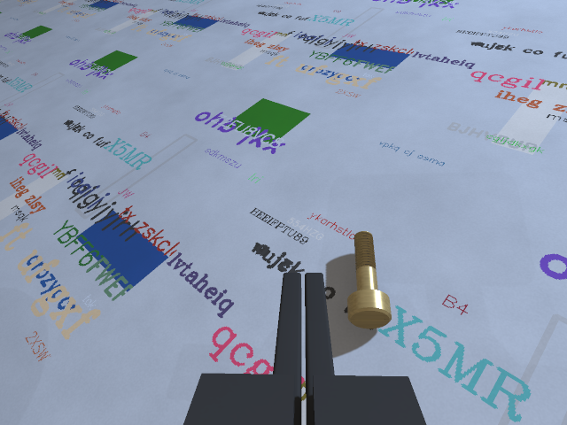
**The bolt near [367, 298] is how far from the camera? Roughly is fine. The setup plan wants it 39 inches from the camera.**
5 inches.

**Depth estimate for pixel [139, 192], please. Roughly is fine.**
9 inches.

